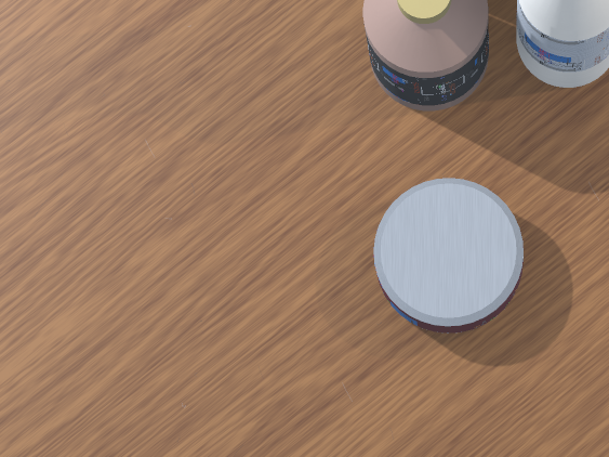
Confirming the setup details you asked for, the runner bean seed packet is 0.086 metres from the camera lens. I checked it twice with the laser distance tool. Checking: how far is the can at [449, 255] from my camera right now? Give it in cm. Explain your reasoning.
Real size ≈ 8.4 cm
Edge pixels: (374, 255), (523, 255)
Size in the image = 523 - 374 = 149 px
Focal length ≈ 3220 px
Depth = focal length × real size / size in the image = 3220 × 8.4 / 149 = 181.5 cm
